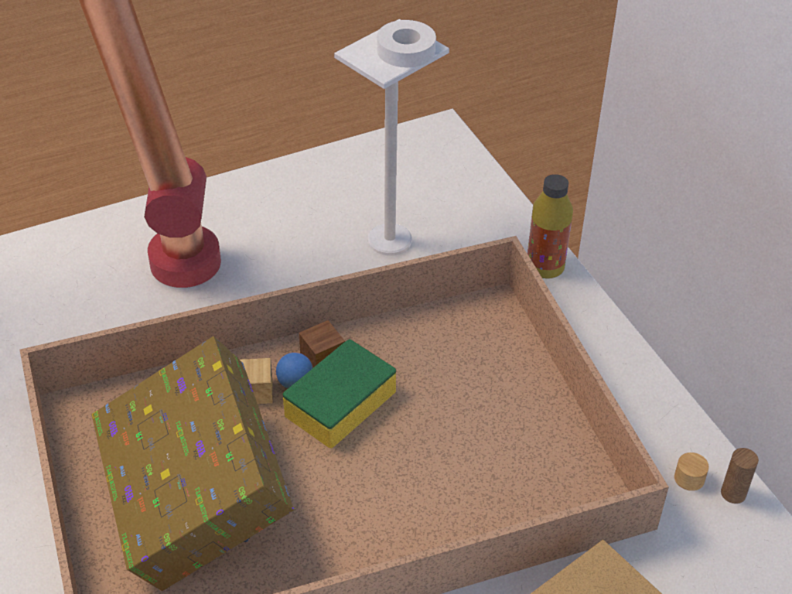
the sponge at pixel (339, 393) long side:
0.4 ft
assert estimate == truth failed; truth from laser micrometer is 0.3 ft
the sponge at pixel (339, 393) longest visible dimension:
0.3 ft
